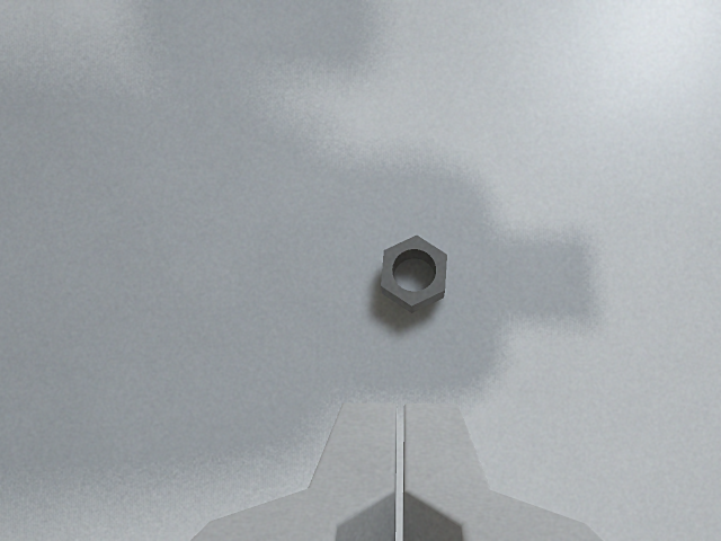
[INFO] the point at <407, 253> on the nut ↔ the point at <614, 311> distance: 55 millimeters.
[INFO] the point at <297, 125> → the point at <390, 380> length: 75 millimeters.
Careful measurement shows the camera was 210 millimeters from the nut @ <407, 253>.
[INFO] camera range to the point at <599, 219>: 216 millimeters.
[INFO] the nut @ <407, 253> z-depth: 210 millimeters.
